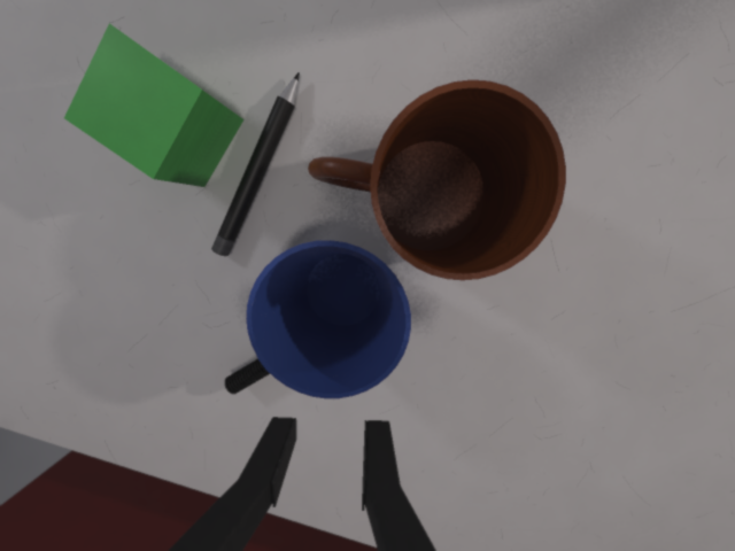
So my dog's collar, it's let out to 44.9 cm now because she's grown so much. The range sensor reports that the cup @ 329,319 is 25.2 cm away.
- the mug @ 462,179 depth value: 23 cm
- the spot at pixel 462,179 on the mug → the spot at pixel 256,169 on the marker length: 14.3 cm
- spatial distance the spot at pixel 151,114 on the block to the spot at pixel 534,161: 20.1 cm
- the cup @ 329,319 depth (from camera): 25.2 cm
